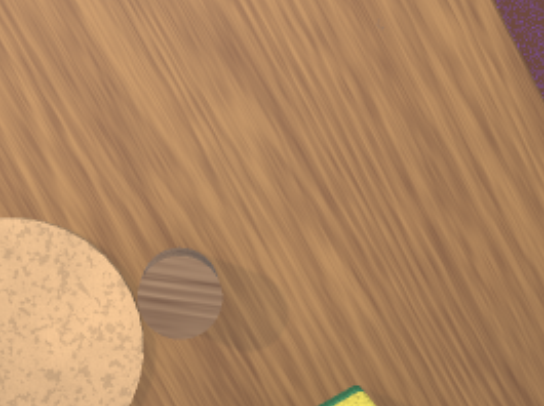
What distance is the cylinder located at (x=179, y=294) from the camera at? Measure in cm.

22.5

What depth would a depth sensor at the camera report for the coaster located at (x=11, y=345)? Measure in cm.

23.4

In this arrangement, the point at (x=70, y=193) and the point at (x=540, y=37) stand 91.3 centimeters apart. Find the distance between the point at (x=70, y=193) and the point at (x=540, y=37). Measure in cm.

91.3

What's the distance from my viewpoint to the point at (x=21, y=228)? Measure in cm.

24.5

